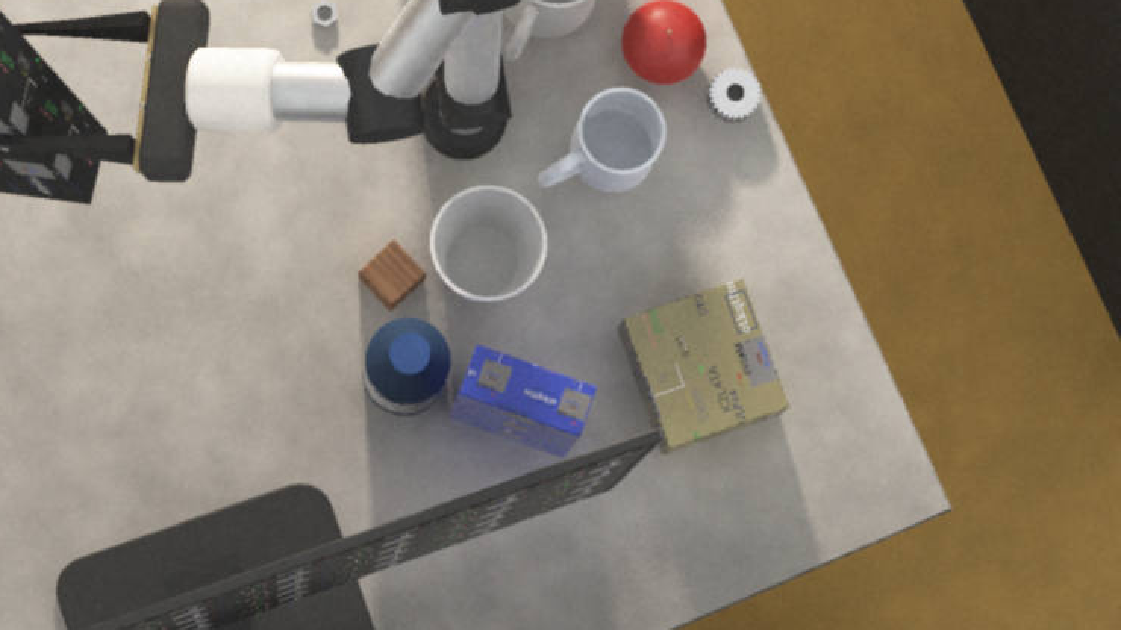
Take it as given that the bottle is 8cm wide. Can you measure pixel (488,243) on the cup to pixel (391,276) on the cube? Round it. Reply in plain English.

In the real scene, pixel (488,243) on the cup and pixel (391,276) on the cube are separated by 11cm, point to point.

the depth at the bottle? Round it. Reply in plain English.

The camera is separated from the bottle by 341cm.

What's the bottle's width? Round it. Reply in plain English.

Measured across, the bottle comes to 8cm.

